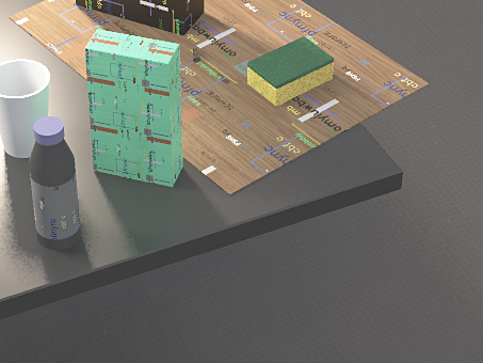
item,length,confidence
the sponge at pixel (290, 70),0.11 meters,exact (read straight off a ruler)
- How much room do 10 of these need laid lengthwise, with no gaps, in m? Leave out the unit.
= 1.1
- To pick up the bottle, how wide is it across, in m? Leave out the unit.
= 0.05
